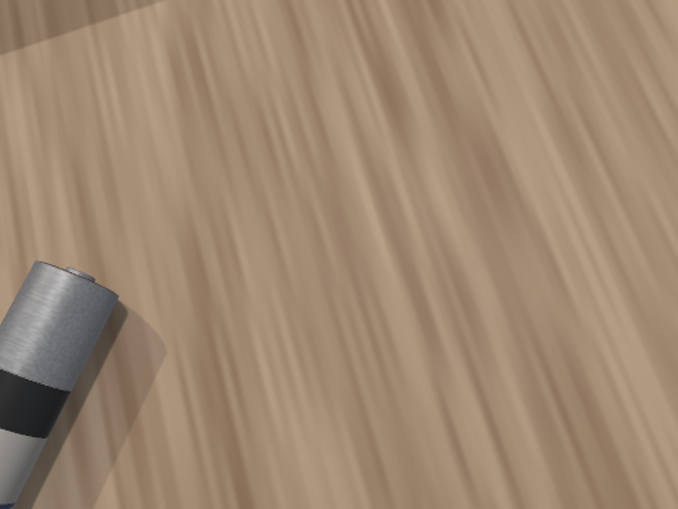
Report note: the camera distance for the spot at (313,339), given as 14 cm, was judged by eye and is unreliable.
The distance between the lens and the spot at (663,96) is 15 cm.
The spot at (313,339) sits 15 cm from the camera.
